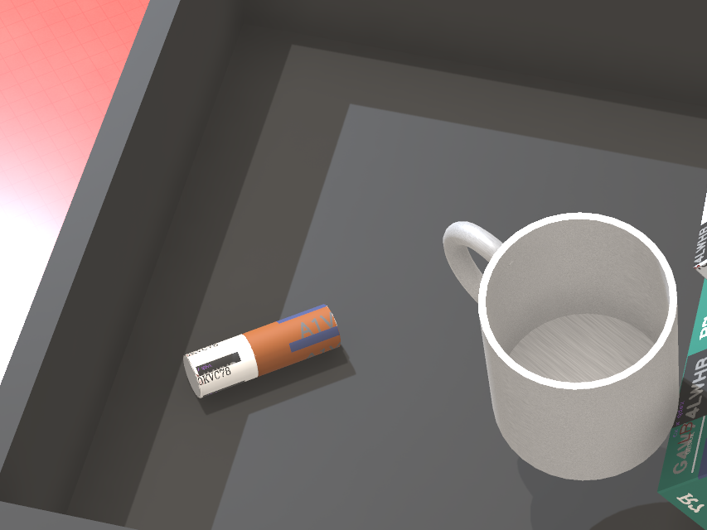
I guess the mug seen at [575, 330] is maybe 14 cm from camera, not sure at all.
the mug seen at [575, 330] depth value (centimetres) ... 133
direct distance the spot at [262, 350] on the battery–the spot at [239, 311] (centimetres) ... 4
